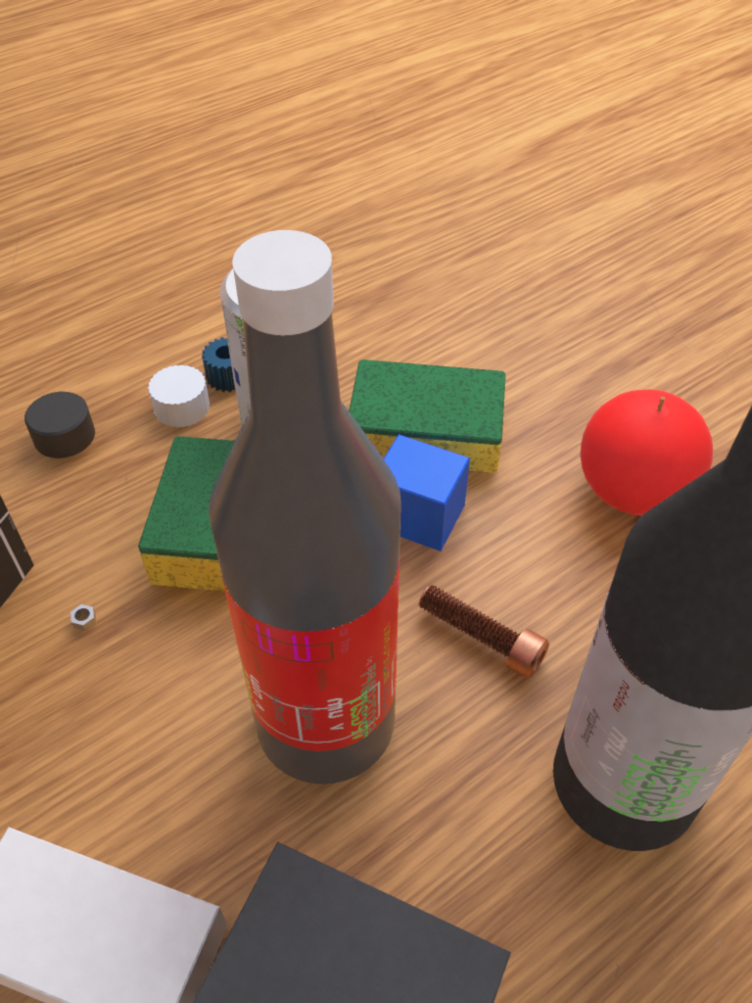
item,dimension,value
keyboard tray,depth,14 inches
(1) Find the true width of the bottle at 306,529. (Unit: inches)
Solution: About 2.9 inches across.
